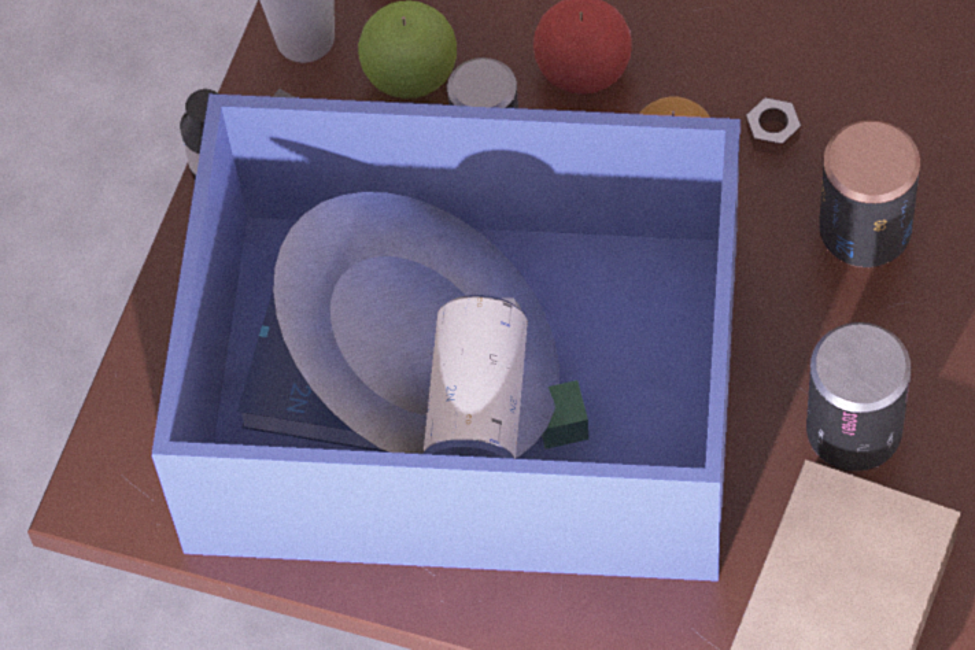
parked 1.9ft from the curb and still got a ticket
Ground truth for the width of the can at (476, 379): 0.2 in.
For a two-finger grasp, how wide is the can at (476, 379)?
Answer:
Roughly 0.2ft. The 0.2 in figure must have the wrong number or unit.
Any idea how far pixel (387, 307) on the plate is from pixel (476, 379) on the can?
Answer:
About 0.4ft
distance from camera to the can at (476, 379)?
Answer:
About 7.4ft
